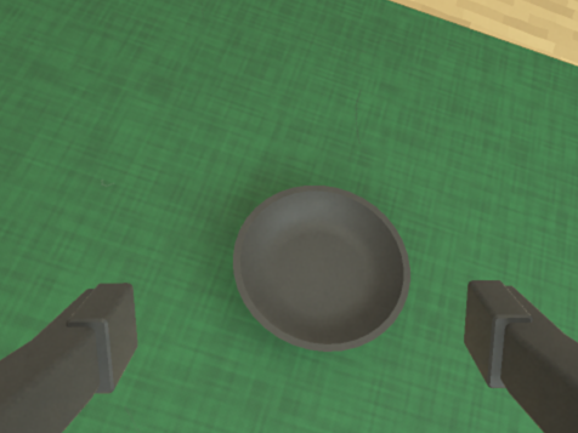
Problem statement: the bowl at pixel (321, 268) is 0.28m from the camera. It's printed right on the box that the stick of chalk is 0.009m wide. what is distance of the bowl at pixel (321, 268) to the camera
0.28m
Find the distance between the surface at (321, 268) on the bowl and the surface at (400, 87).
0.119m
